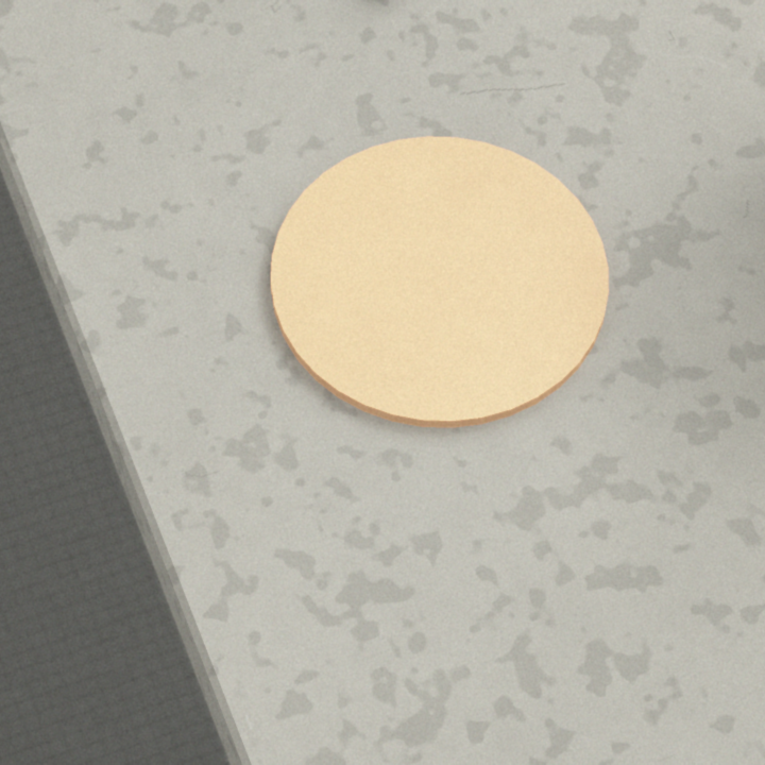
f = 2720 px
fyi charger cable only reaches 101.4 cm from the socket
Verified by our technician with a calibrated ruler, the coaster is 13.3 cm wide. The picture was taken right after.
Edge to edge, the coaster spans 13.3 cm.
